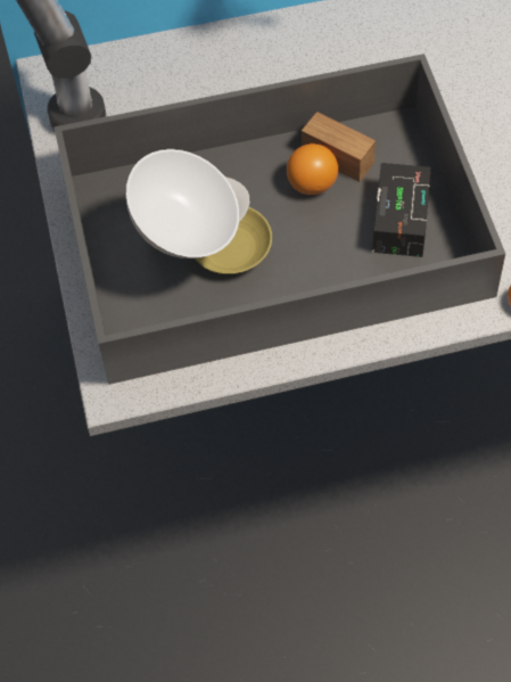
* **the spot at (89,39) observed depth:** 2.41 metres.
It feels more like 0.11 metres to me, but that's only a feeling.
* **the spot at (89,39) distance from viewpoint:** 2.41 metres.
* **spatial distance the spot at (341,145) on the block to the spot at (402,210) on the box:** 0.16 metres.
